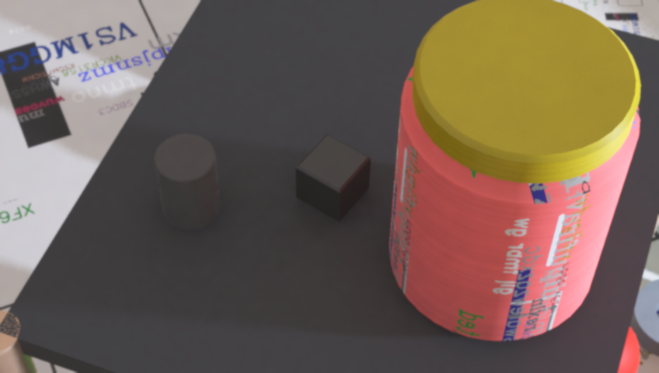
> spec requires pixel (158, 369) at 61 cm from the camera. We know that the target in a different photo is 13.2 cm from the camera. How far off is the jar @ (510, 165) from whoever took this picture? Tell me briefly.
It's 41.4 cm away.
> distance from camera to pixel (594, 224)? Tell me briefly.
It's roughly 45.1 cm from the lens.
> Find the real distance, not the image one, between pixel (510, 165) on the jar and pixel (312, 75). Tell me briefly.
Roughly 19.6 cm.
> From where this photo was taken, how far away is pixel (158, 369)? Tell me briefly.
Maybe 49.5 cm.
